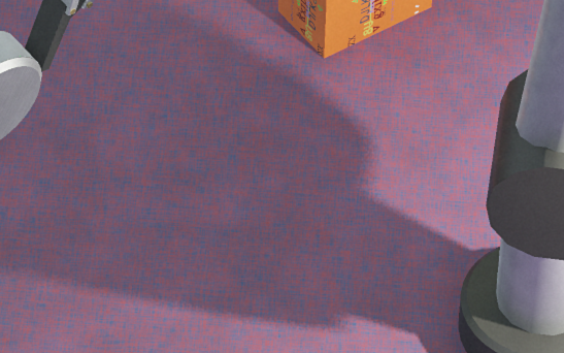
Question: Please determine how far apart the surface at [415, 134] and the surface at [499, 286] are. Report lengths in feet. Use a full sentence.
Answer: Taking depth into account, the surface at [415, 134] and the surface at [499, 286] are 0.7 feet apart.

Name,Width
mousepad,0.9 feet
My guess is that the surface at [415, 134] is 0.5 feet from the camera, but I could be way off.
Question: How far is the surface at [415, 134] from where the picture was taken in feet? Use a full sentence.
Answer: The range from the camera to the surface at [415, 134] is 9 feet.

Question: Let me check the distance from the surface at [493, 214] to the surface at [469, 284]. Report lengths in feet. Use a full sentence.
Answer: The surface at [493, 214] and the surface at [469, 284] are 0.5 feet apart.

